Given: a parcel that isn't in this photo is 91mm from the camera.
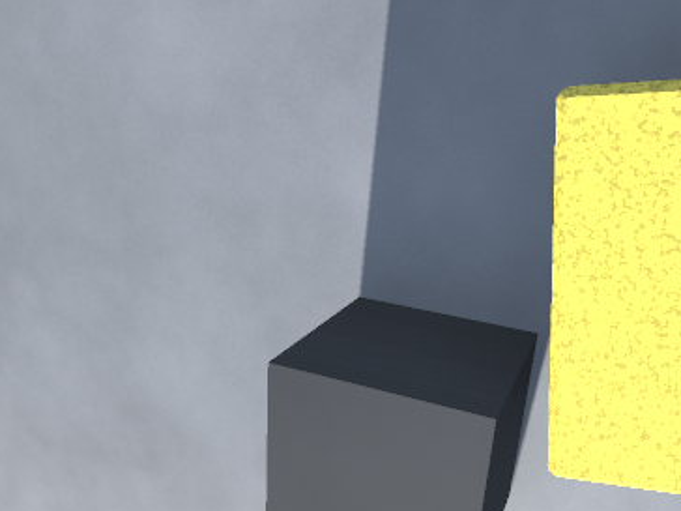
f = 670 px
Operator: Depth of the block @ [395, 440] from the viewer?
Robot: 148mm.
